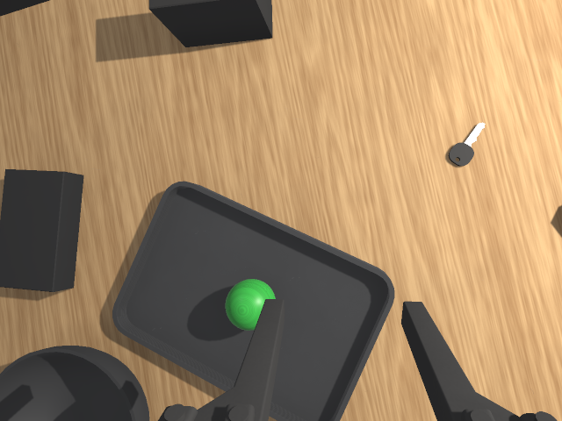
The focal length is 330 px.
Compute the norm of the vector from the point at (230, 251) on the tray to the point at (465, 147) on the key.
0.233 m.
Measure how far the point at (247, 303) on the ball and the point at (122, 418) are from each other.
0.188 m.
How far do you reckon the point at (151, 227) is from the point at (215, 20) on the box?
0.196 m.
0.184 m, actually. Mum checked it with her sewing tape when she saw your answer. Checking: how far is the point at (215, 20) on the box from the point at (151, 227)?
0.184 m.
